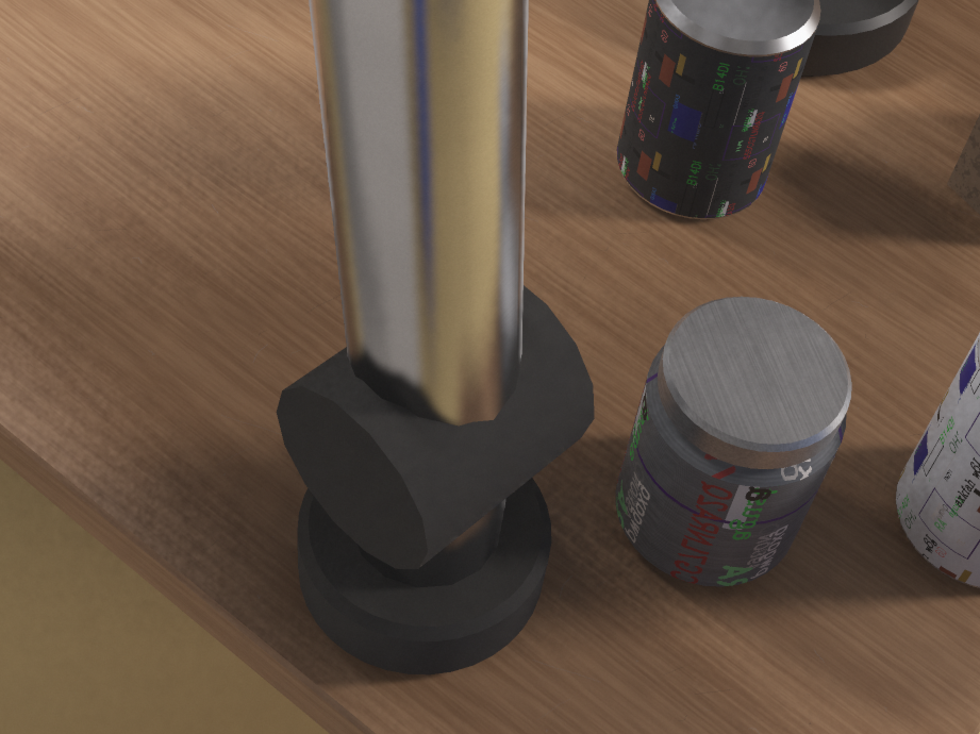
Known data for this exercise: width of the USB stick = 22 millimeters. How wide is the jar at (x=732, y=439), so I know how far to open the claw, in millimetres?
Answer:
73 millimeters
